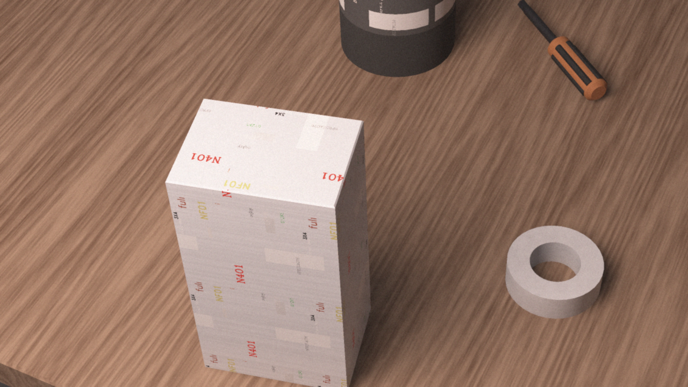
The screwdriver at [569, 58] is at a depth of 0.891 metres.
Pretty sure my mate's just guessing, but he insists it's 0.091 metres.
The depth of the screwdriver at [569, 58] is 0.891 metres.
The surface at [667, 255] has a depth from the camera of 0.787 metres.
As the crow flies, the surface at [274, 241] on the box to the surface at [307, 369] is 0.115 metres.
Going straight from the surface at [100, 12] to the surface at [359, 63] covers 0.222 metres.
